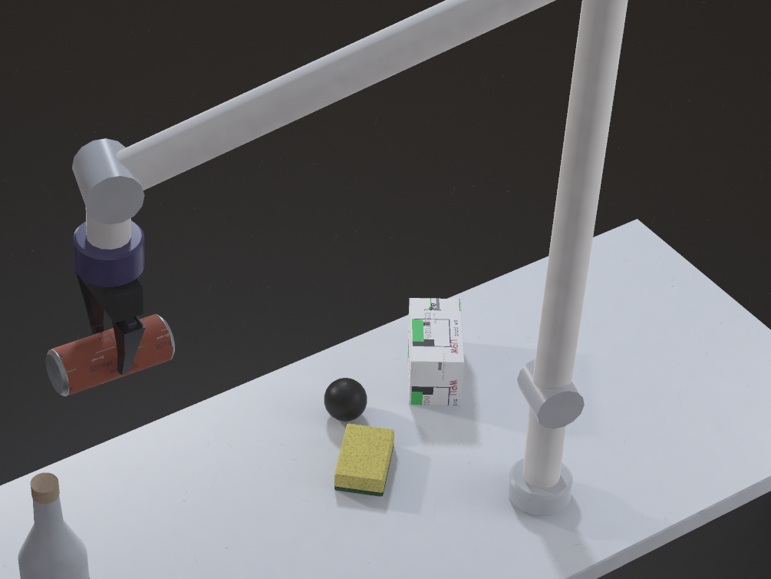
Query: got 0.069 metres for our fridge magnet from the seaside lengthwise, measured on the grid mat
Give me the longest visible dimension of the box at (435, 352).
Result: 0.15 metres
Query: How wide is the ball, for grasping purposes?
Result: 0.06 metres
